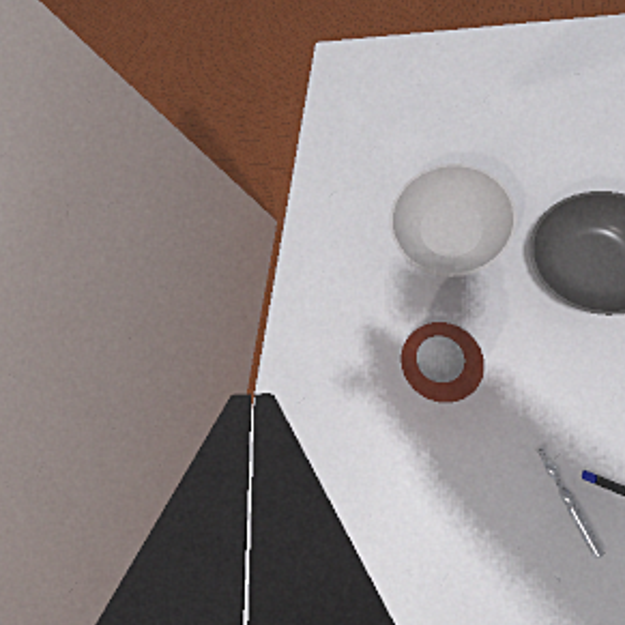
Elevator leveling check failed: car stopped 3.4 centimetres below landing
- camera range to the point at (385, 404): 45.3 centimetres
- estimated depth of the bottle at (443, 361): 32.9 centimetres
